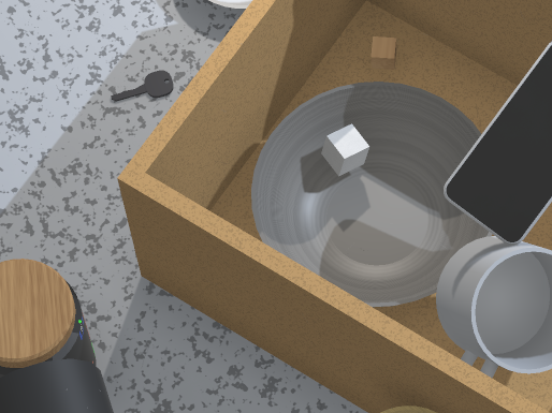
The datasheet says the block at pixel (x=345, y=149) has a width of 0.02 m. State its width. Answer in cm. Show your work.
Physical size ≈ 2.0 cm (given)
There's nothing to calculate: the width is 2.0 cm.
